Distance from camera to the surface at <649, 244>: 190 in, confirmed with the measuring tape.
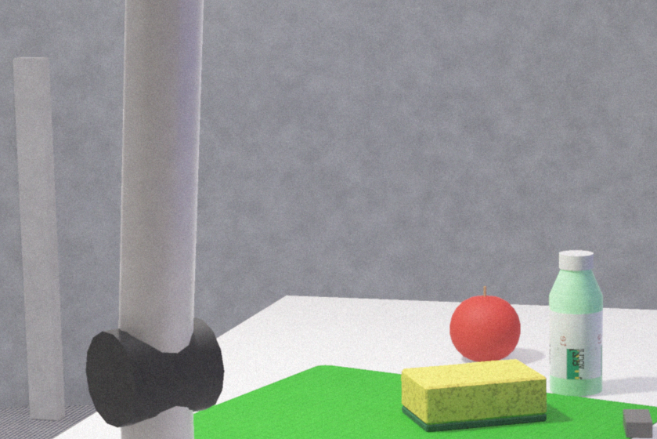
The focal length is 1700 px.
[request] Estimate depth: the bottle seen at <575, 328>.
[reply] 57.5 in.
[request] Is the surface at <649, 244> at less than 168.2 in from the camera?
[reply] No.
